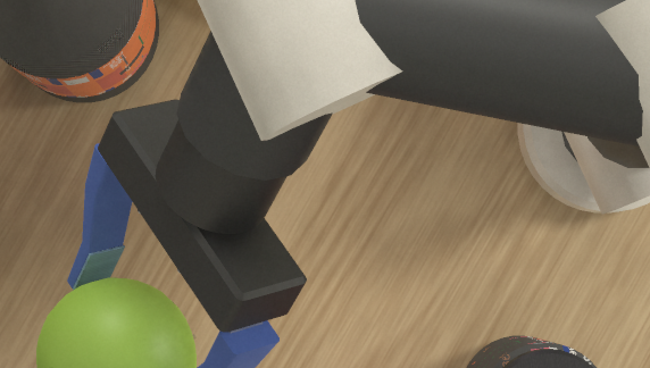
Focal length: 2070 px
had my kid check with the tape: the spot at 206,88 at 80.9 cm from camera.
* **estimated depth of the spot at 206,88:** 80.9 cm
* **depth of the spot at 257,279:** 84.6 cm
